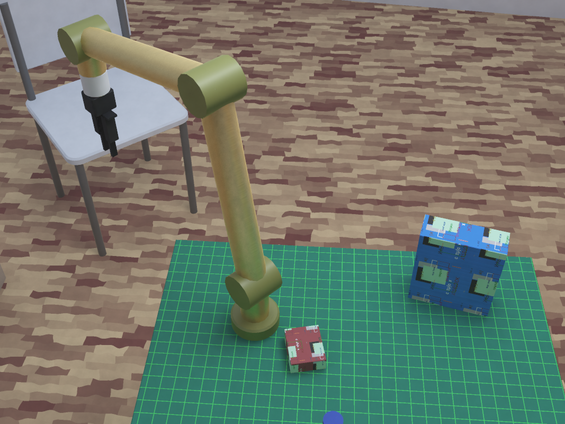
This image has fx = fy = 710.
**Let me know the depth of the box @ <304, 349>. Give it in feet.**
4.5 ft

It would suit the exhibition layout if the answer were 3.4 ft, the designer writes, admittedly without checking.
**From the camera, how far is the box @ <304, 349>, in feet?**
4.5 ft

